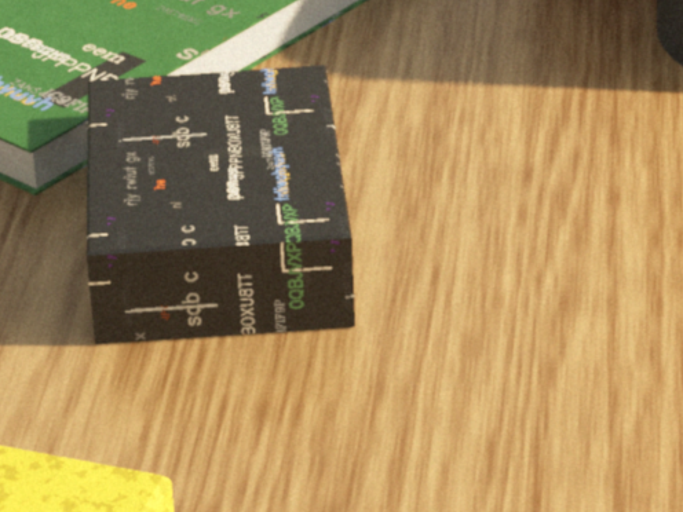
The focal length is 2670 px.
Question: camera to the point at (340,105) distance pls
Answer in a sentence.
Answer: The depth of the point at (340,105) is 808 millimetres.

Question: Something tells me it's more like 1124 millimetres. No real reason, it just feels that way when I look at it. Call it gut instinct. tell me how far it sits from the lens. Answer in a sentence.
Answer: Relative to the camera, the point at (340,105) sits at a depth of 808 millimetres.

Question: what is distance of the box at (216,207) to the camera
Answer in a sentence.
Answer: The distance from the camera to the box at (216,207) is 706 millimetres.

